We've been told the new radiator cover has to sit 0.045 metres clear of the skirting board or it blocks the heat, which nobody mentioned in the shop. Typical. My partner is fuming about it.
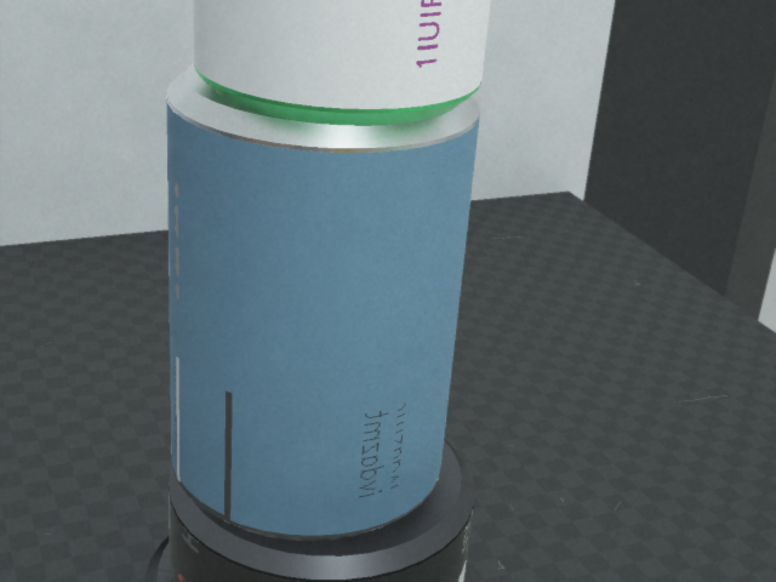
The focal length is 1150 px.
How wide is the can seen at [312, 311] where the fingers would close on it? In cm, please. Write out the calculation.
Distance ~ 28.3 cm
Opposite edges: (169, 293), (457, 325)
Size in the image = sqrt((457 - 169)**2 + (325 - 293)**2) = 290 px
True size = distance * size in the image / focal length = 28.3 * 290 / 1150 = 7.1 cm
